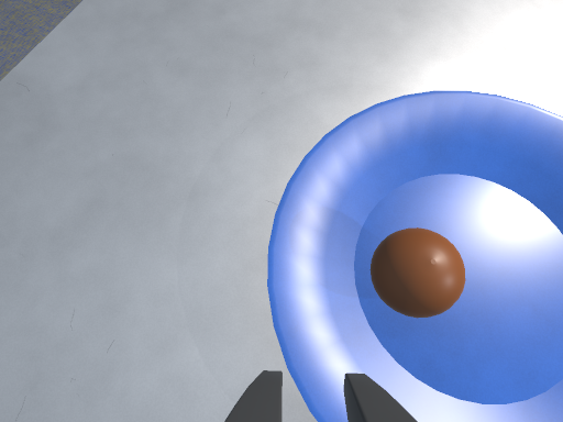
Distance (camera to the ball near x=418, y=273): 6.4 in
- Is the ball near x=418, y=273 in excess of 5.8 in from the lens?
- Yes.
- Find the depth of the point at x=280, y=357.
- 7.7 in.
